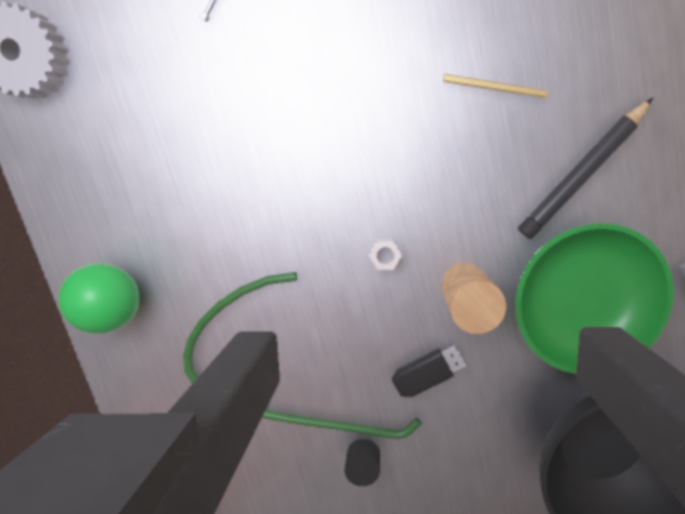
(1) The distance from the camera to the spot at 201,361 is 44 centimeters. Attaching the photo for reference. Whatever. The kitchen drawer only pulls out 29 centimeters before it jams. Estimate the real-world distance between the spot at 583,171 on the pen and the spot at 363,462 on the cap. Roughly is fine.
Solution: 29 centimeters.
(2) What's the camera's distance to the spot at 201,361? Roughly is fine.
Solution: 44 centimeters.
